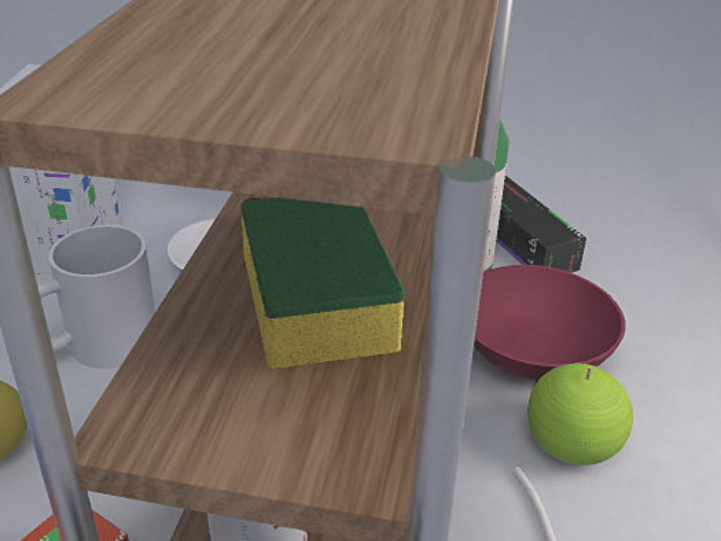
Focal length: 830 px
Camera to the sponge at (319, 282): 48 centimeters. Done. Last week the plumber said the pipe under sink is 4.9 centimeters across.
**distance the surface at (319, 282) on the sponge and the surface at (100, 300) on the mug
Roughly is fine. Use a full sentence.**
The surface at (319, 282) on the sponge and the surface at (100, 300) on the mug are 34 centimeters apart.

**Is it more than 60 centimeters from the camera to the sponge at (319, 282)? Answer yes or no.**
no

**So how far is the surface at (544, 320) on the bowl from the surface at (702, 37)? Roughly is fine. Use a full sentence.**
Measured point to point, the surface at (544, 320) on the bowl and the surface at (702, 37) are 102 centimeters apart.

